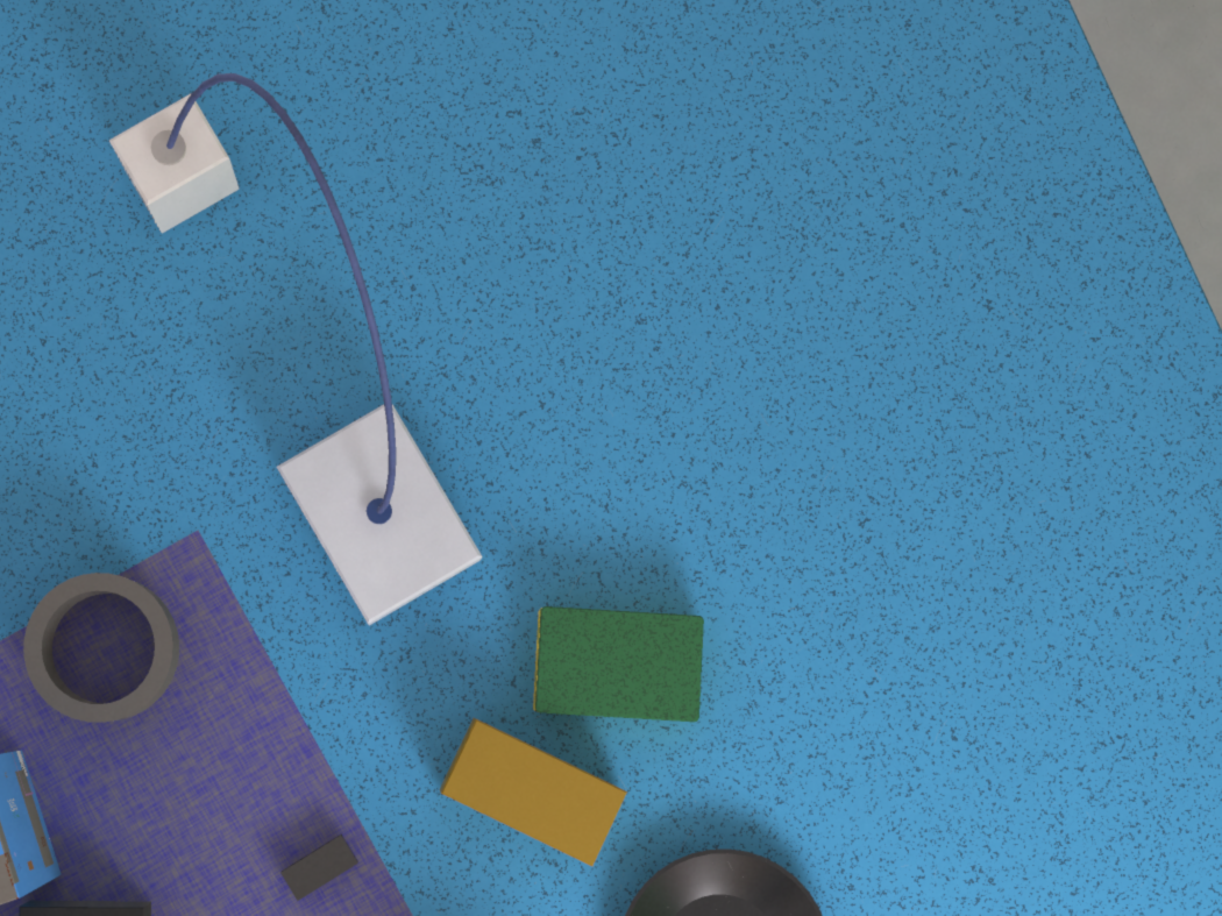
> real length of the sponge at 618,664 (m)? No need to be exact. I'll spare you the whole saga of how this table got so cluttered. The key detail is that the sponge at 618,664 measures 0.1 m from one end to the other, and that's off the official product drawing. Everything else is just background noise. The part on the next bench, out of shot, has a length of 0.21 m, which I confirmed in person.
0.1 m.
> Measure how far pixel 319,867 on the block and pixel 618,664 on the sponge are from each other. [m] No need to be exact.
Straight line: 0.2 m.
